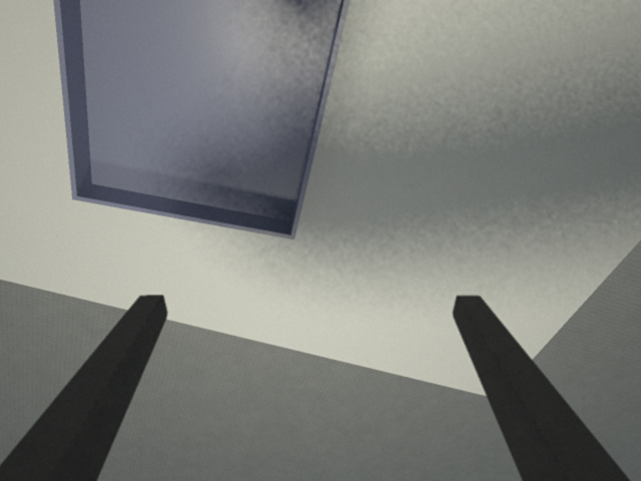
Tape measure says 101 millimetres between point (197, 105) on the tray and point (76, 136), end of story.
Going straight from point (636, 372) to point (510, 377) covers 2795 millimetres.
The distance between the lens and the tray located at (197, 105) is 326 millimetres.
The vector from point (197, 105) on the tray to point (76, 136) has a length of 101 millimetres.
